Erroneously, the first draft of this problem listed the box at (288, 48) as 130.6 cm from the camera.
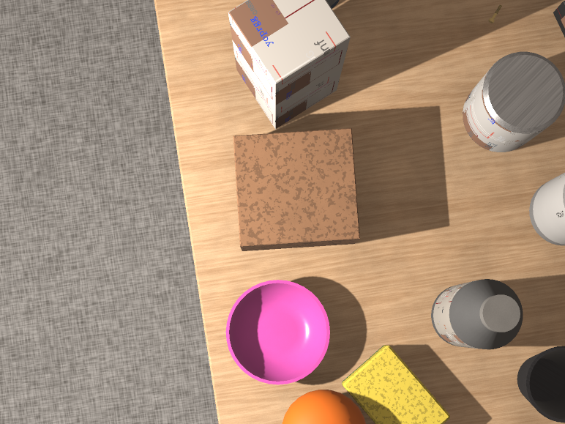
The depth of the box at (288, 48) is 84.9 cm.
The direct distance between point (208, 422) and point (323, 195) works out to 102.2 cm.
